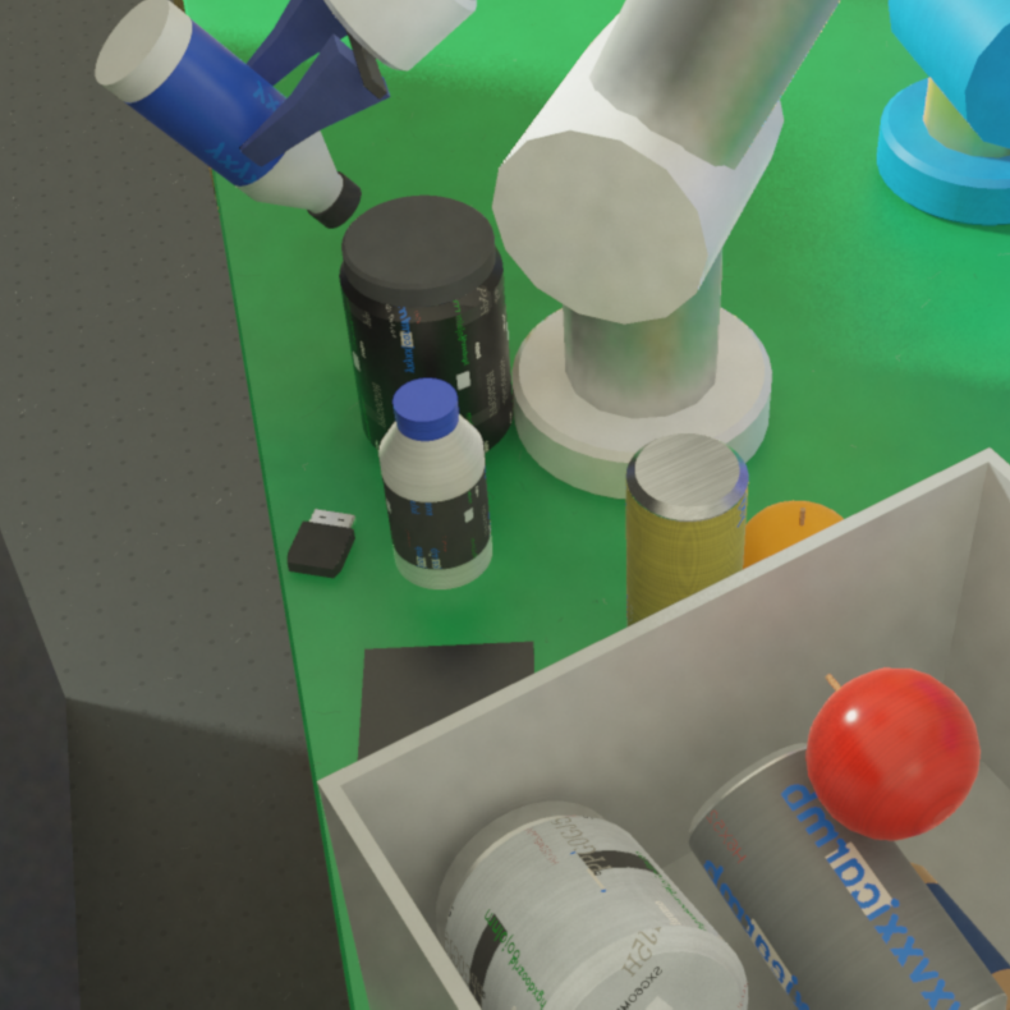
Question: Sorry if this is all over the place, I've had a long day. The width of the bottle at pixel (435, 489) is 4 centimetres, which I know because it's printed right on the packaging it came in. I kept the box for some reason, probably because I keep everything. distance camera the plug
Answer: 72 centimetres.

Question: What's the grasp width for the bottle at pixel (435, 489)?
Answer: It's 4 centimetres.

